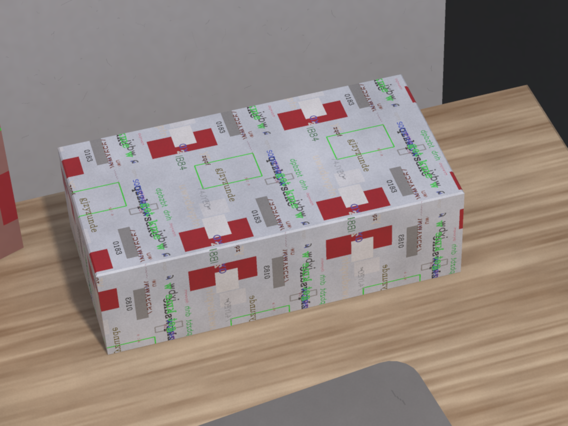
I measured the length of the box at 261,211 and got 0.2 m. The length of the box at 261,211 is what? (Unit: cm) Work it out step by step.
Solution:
True size = 20.0 cm (given)
Answer: 20.0 cm
